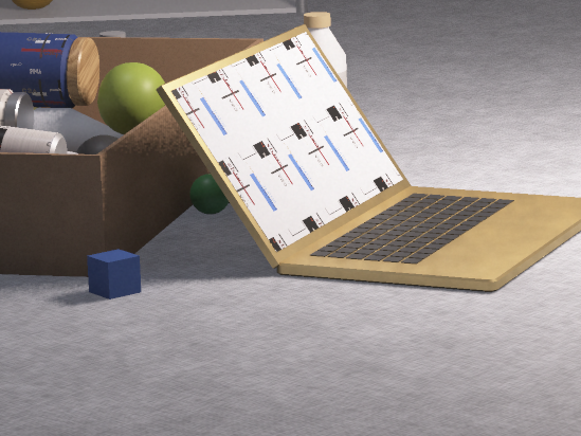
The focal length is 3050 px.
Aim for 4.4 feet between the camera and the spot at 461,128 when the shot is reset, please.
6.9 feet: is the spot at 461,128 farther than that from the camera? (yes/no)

Yes

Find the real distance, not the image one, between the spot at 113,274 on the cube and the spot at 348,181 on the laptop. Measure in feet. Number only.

1.1

